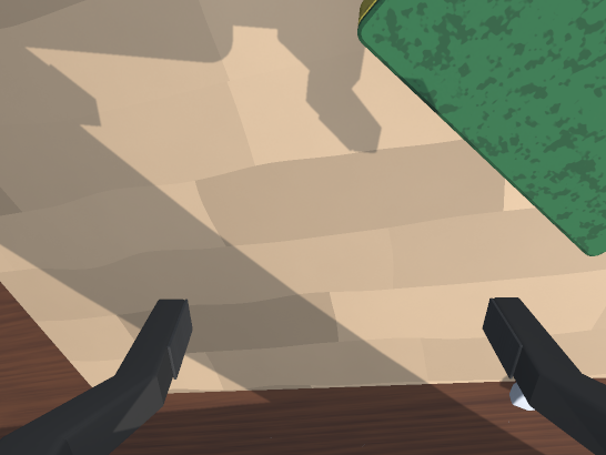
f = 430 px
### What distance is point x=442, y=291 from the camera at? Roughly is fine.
0.2 m

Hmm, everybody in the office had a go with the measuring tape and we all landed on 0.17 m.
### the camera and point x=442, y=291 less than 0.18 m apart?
yep

